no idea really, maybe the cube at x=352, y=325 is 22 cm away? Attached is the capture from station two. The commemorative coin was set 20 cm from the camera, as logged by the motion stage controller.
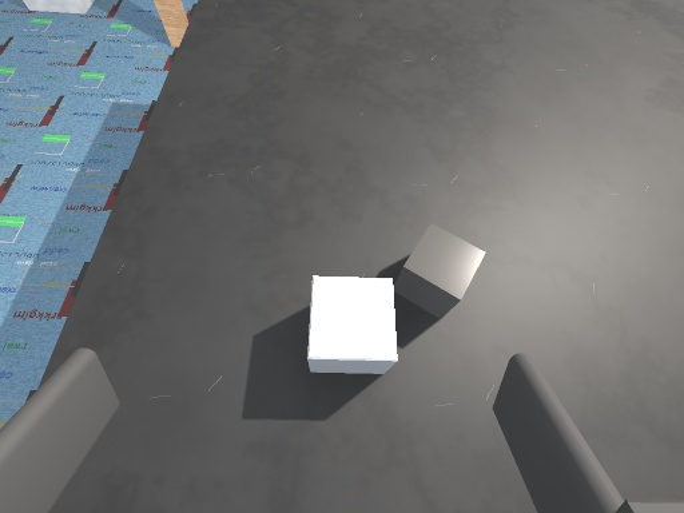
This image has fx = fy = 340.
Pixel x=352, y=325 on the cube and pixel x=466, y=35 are 44 cm apart.
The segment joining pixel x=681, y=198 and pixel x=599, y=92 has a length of 16 cm.
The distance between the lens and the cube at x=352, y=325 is 20 cm.
